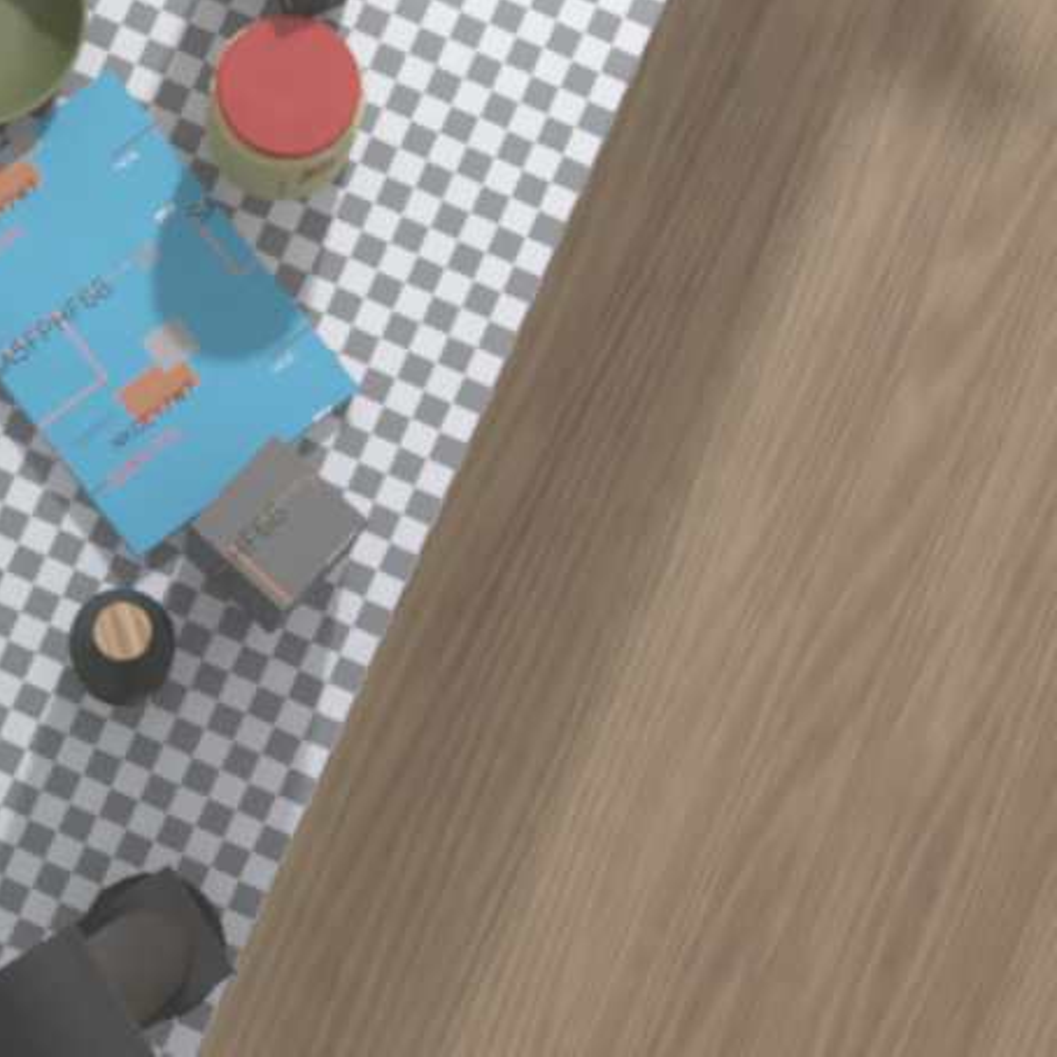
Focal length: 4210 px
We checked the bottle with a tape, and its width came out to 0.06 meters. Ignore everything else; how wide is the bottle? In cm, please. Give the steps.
True size ≈ 6.0 cm (your figure)
There's nothing to calculate: the width is 6.0 cm.
